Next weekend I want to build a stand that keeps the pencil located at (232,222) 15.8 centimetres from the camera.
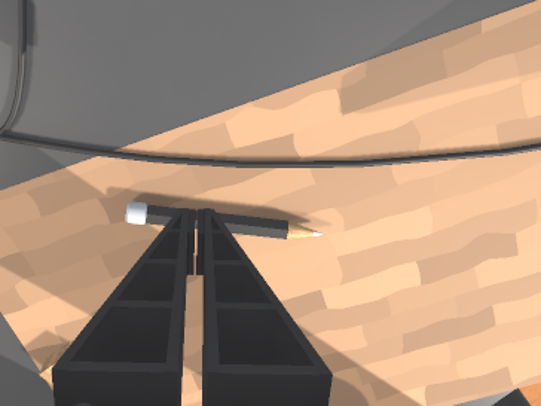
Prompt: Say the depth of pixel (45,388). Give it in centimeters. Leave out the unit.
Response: 27.3

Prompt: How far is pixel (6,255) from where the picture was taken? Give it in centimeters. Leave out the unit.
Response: 23

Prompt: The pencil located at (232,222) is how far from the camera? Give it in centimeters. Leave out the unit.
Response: 22.7

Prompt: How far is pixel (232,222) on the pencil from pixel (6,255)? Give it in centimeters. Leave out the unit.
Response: 11

